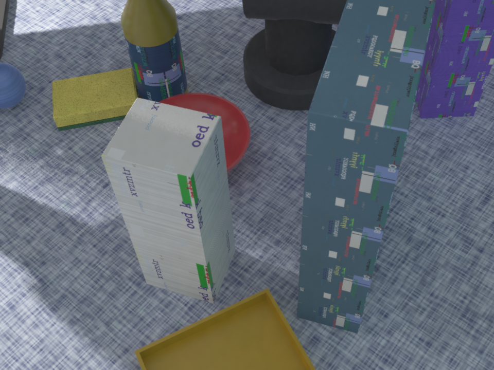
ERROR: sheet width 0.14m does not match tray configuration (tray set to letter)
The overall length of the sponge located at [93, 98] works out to 0.1m.
